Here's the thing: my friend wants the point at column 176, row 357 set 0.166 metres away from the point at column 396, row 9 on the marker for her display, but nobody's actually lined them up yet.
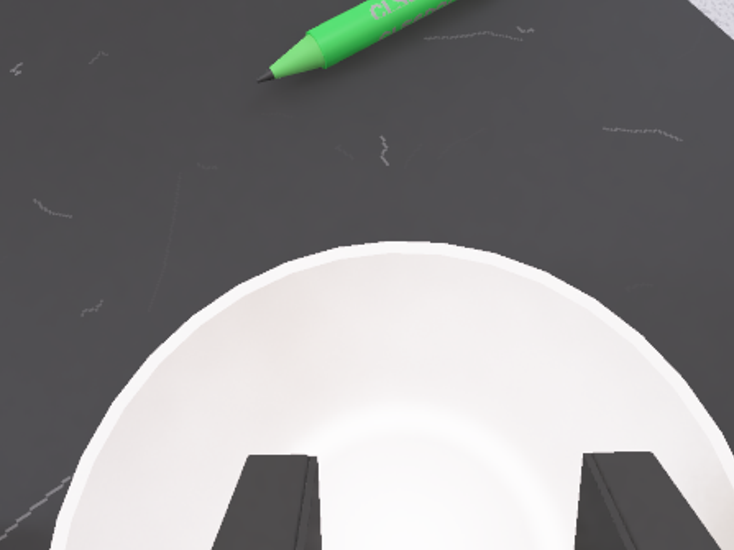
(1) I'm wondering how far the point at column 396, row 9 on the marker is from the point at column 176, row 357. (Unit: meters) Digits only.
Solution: 0.126
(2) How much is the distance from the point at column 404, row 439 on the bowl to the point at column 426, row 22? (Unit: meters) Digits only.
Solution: 0.134
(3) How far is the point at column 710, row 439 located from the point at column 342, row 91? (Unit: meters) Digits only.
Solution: 0.14
